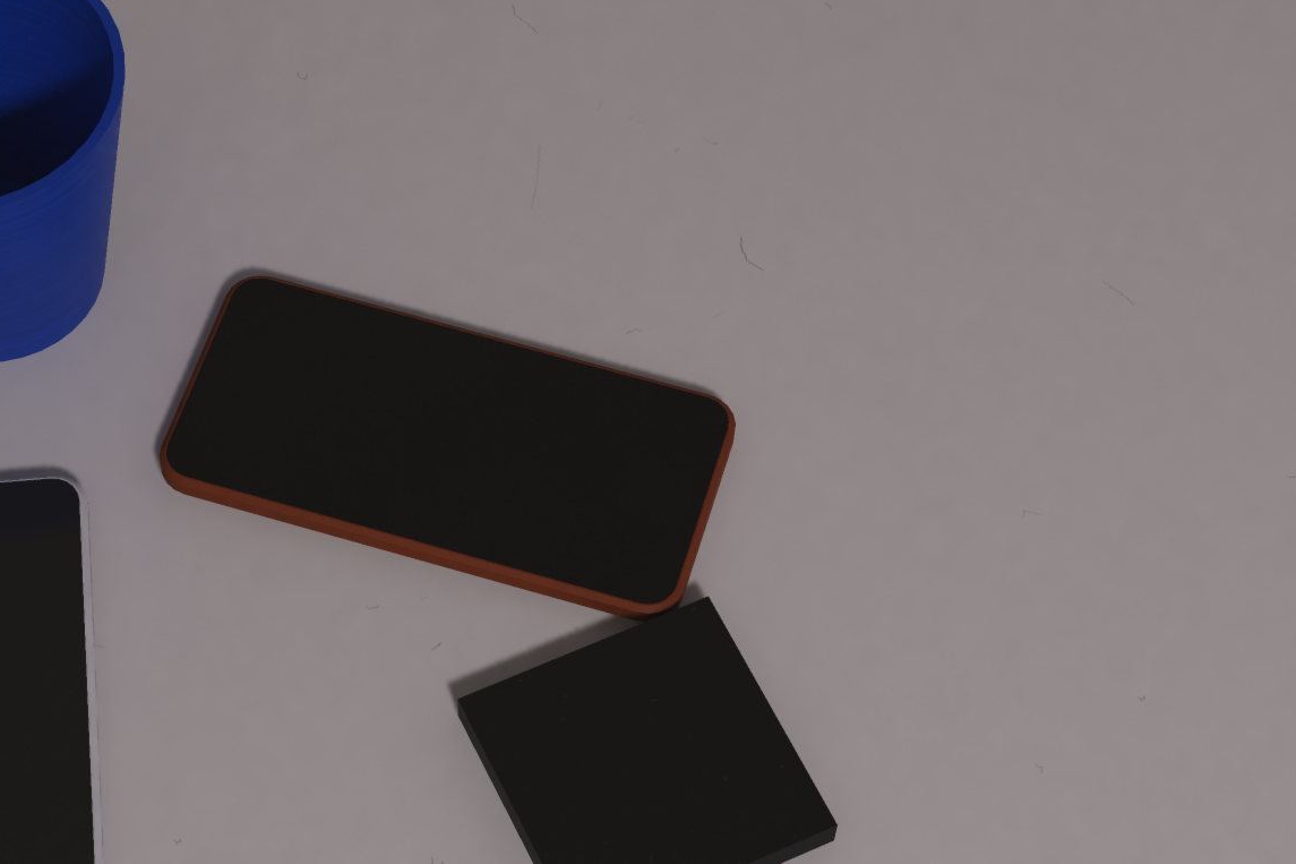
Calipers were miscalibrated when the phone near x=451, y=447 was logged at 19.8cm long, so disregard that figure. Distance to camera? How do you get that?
Actual size: about 15.0 cm
Edge pixels: (193, 373), (707, 517)
Size in the image = sqrt((707 - 193)^2 + (517 - 373)^2) = 534 px
Focal length: about 3380 px
Depth = focal length * actual size / size in the image = 3380 * 15.0 / 534 = 94.9 cm
